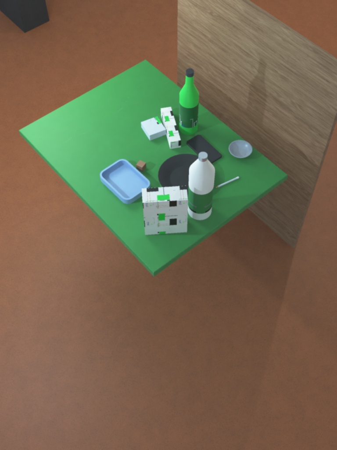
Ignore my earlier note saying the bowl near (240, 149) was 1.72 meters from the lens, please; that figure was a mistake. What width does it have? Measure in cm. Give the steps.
Depth ≈ 232.2 cm
Opposite edges: (228, 148), (252, 148)
Size in the image = 252 − 228 = 24 px
Focal length ≈ 580 px
Actual size = depth × size in the image / focal length = 232.2 × 24 / 580 = 9.6 cm
